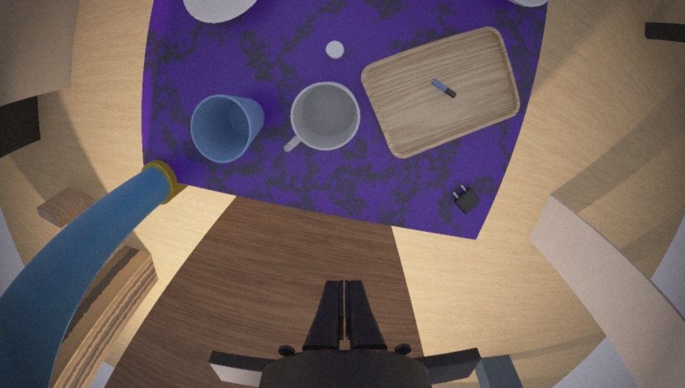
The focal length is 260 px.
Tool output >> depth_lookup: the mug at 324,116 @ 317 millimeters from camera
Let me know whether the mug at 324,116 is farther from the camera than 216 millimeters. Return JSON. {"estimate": true}
